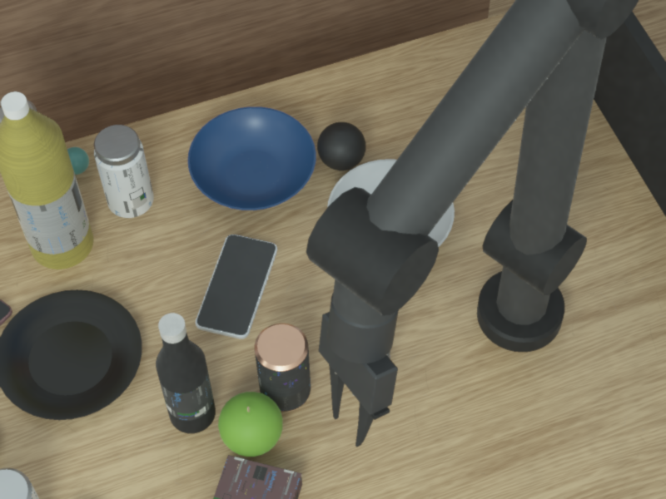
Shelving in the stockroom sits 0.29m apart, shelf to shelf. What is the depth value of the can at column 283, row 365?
~1.6m
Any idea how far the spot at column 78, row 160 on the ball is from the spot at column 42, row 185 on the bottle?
~0.22m
